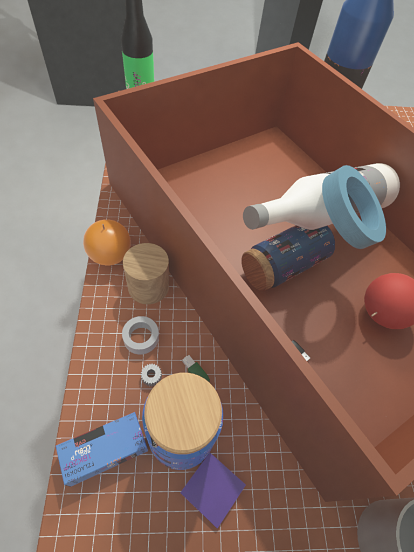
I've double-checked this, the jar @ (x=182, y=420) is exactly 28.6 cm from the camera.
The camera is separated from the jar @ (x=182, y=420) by 28.6 cm.
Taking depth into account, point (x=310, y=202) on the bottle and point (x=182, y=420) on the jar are 25.2 cm apart.
